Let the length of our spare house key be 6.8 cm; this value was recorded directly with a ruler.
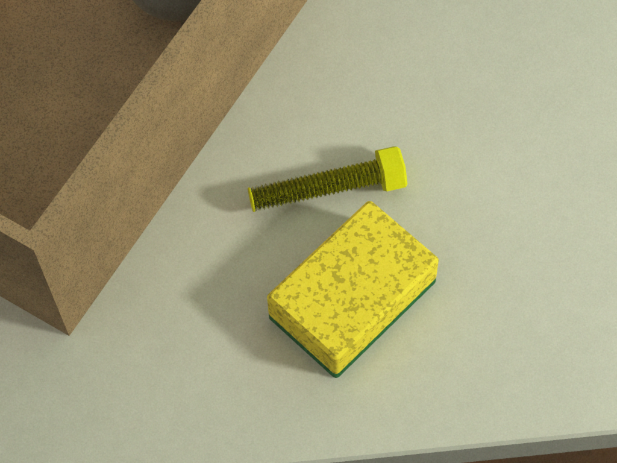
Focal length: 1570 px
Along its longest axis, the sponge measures 9.1 cm.
